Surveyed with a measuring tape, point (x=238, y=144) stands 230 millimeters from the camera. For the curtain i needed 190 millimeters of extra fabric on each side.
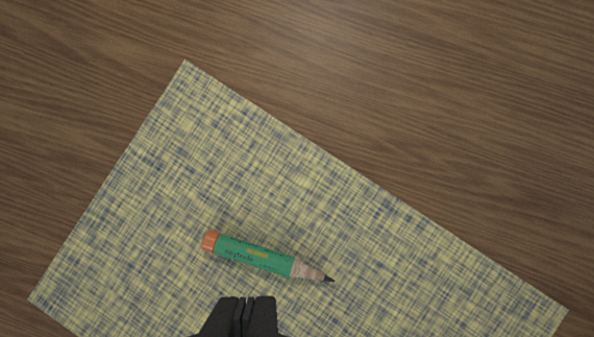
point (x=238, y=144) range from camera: 230 millimeters
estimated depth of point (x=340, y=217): 226 millimeters
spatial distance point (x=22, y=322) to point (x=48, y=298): 23 millimeters
